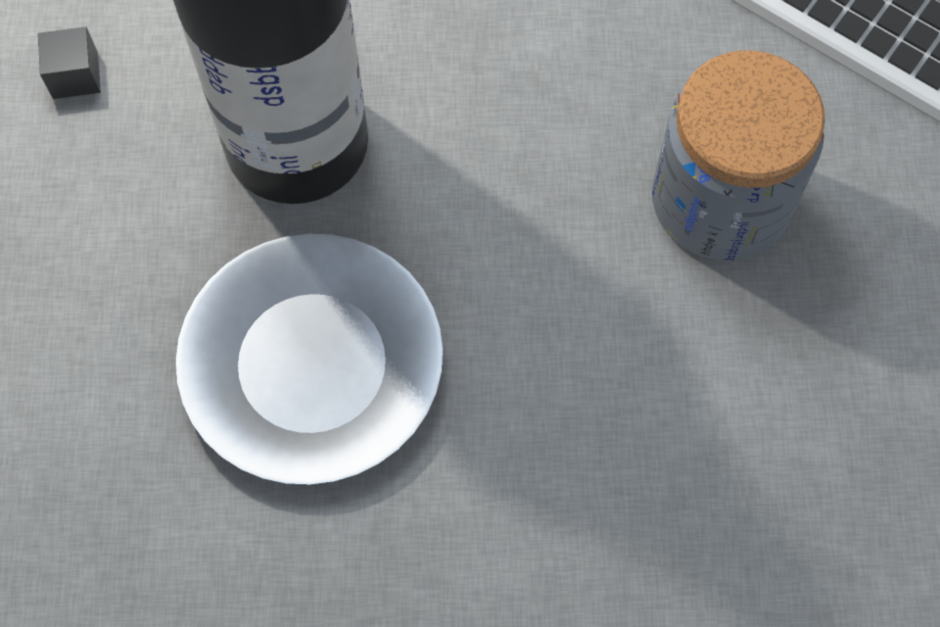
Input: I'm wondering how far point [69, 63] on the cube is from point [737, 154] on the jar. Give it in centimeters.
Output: 40.3
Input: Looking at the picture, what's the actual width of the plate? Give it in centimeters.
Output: 14.9
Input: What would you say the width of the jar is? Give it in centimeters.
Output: 8.1
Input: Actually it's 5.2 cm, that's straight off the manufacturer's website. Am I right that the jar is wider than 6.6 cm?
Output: No
